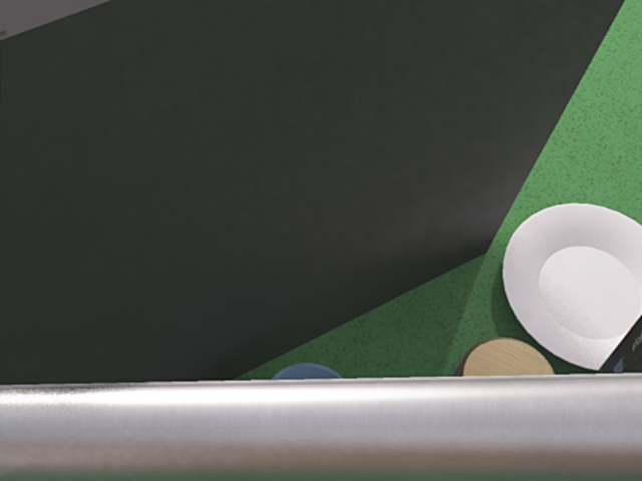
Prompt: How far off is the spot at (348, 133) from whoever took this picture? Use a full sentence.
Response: The distance between the lens and the spot at (348, 133) is 0.95 m.

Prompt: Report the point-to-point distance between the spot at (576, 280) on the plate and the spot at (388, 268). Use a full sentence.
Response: The straight-line distance between the spot at (576, 280) on the plate and the spot at (388, 268) is 0.21 m.

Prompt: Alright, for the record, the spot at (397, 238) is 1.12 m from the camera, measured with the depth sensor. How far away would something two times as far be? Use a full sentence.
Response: Going by the figure you gave, it's 2.24 m.

